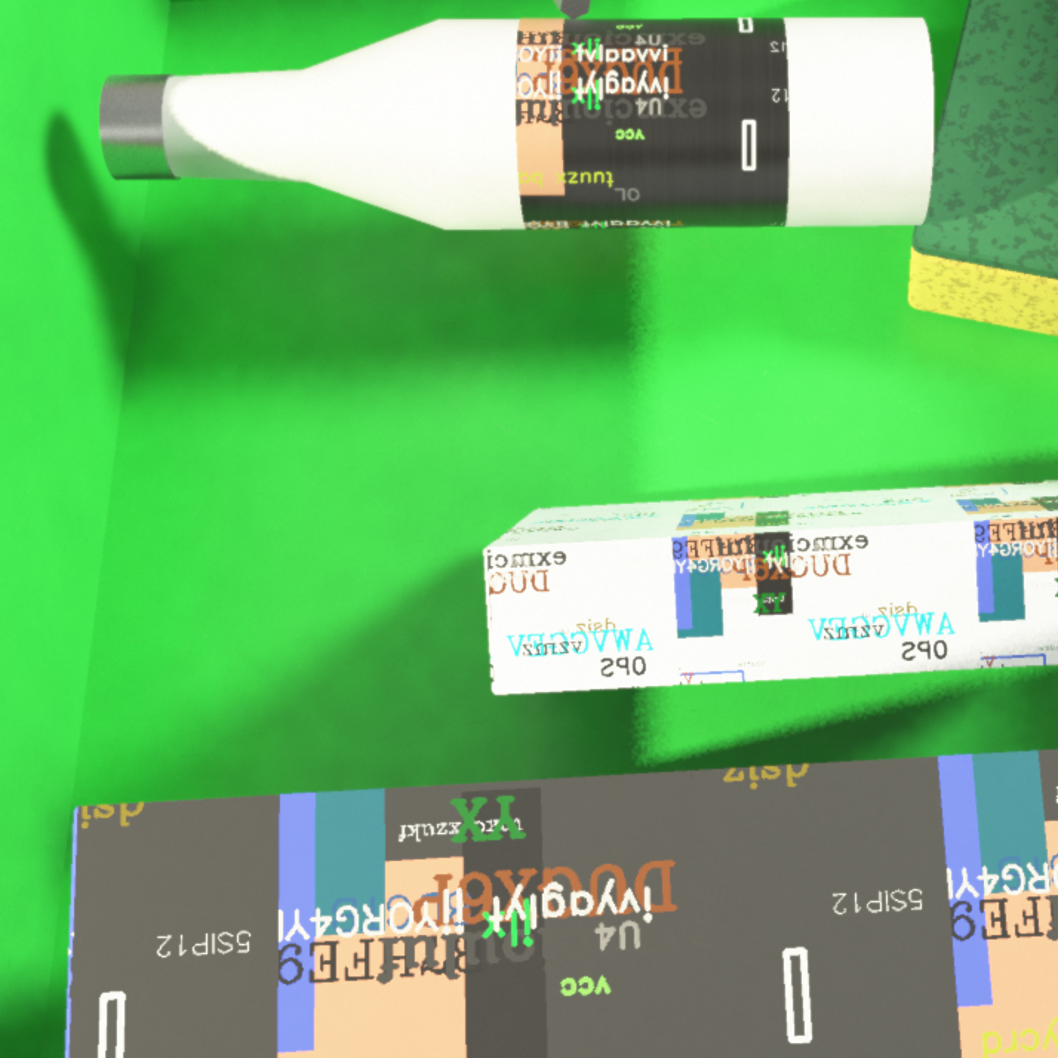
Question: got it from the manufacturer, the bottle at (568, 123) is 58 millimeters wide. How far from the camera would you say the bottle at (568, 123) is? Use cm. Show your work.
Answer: Real size = 5.8 cm, as given
Opposite edges: (516, 20), (516, 228)
Size in pixels = 228 − 20 = 208 px
Focal length ≈ 1890 px
Depth = focal length × real size / size in pixels = 1890 × 5.8 / 208 = 52.7 cm
